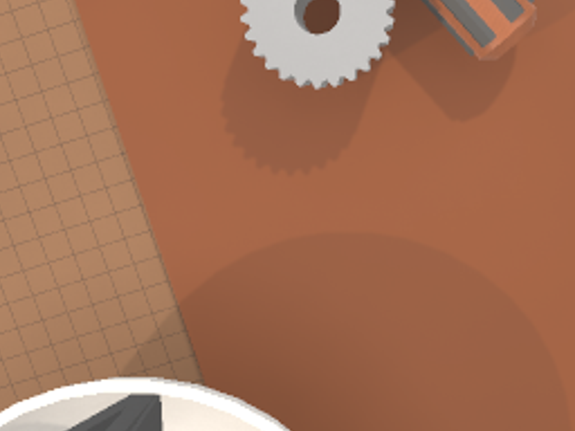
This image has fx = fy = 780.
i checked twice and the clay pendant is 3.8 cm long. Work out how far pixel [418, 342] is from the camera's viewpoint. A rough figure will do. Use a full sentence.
Pixel [418, 342] has a depth from the camera of 24 cm.
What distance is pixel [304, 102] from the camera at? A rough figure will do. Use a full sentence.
The z-distance from the camera to pixel [304, 102] is 23 cm.
